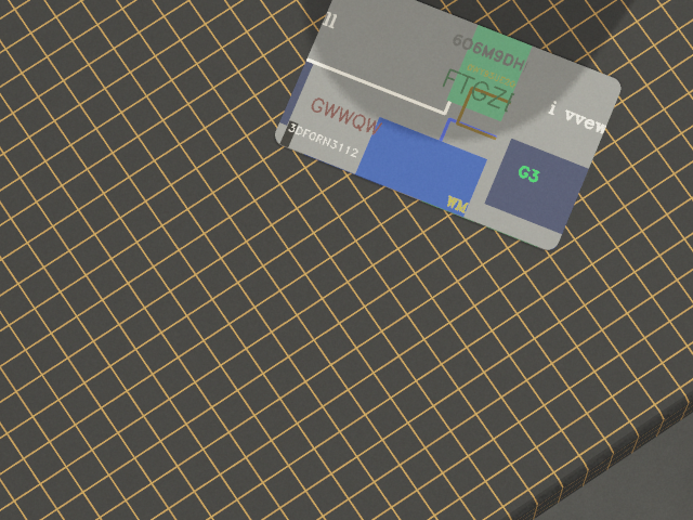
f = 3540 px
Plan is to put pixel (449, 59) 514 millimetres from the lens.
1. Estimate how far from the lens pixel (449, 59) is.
1005 millimetres
